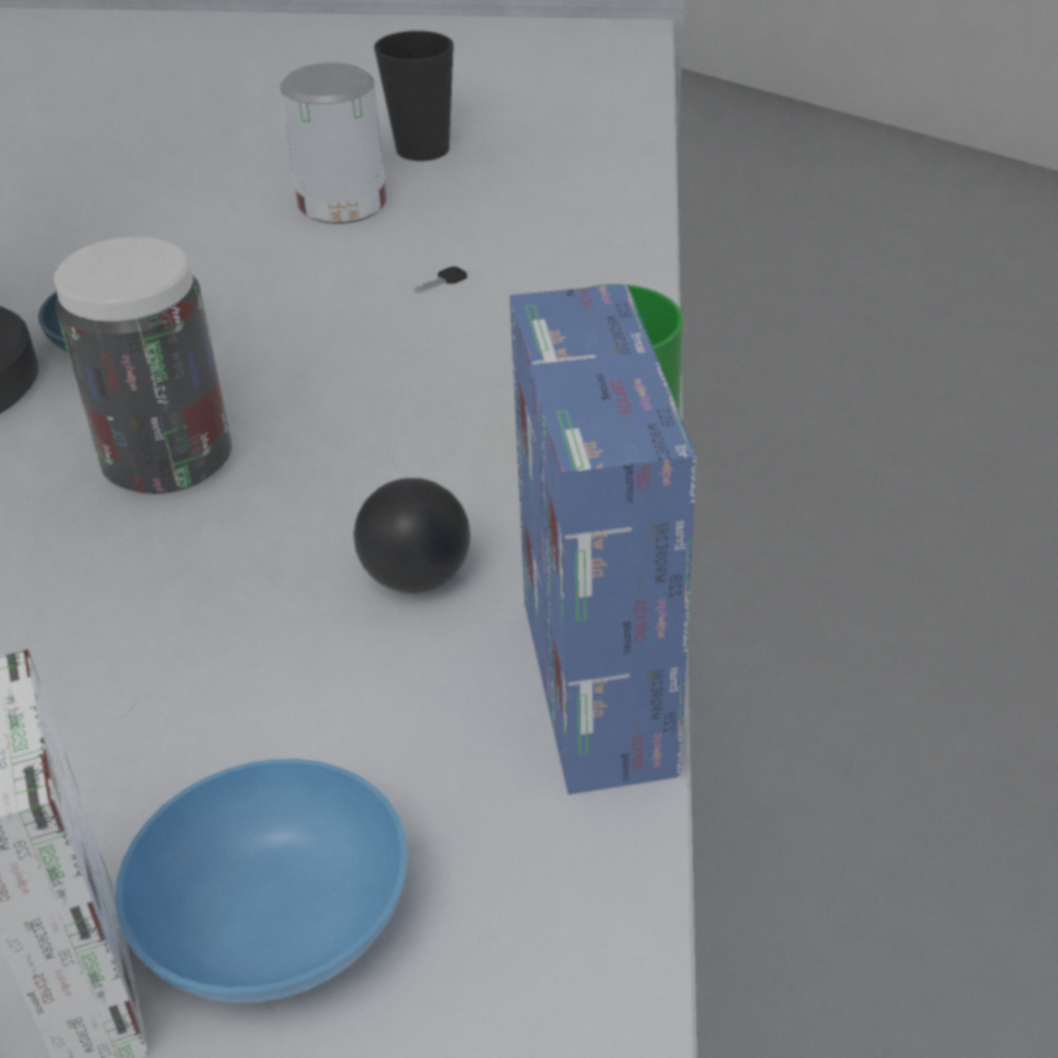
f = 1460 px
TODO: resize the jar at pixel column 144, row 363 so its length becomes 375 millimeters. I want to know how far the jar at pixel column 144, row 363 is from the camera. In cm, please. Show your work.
Real size ≈ 15.7 cm
Edge pixels: (113, 240), (176, 491)
Size in pixels = √((176 - 113)² + (491 - 240)²) = 259 px
Depth = focal length · real size / size in pixels = 1460 · 15.7 / 259 = 88.5 cm
